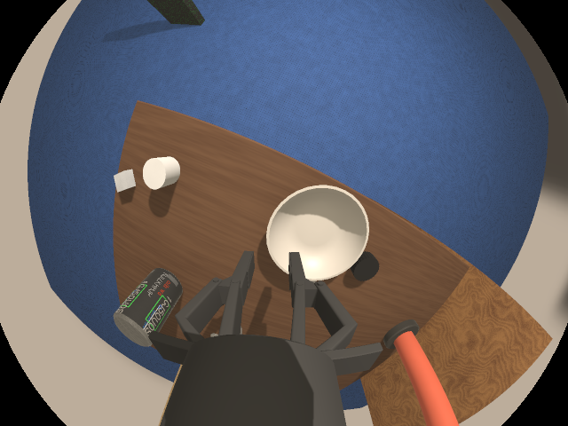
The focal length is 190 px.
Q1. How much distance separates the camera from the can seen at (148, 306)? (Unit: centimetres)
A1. 18.4

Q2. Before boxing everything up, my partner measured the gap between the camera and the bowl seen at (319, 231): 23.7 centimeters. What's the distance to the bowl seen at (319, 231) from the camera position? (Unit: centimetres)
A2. 23.7

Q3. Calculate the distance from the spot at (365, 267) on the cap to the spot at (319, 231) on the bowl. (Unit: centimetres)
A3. 8.6

